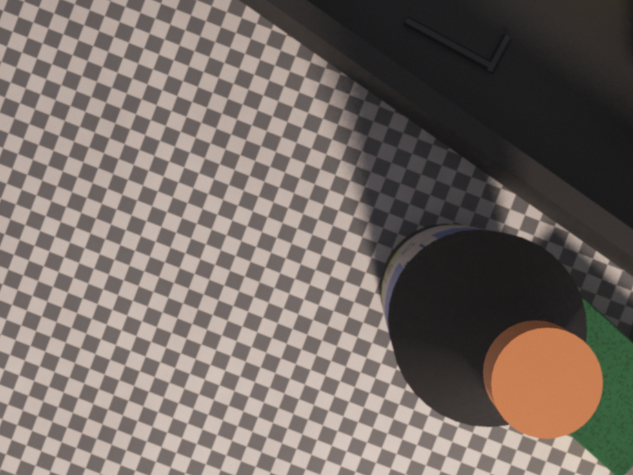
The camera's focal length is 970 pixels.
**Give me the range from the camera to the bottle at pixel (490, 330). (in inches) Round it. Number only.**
11

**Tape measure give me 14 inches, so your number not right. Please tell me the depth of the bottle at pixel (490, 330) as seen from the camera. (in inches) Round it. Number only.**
14

